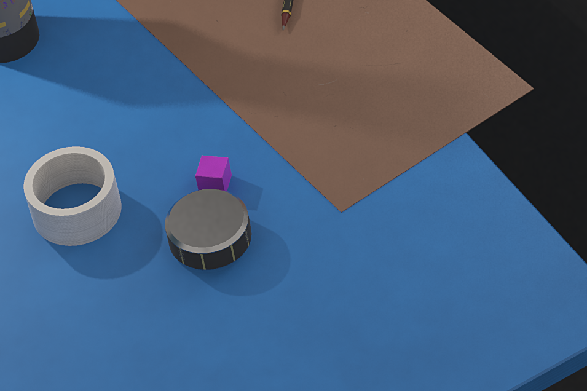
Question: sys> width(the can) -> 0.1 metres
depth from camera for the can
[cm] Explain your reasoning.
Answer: Physical size ≈ 10.0 cm (as stated)
Endpoints: (167, 237), (249, 221)
Apparent size = √((249 - 167)² + (237 - 221)²) = 84 px
Focal length ≈ 2280 px
Depth = focal length × physical size / apparent size = 2280 × 10.0 / 84 = 271.4 cm
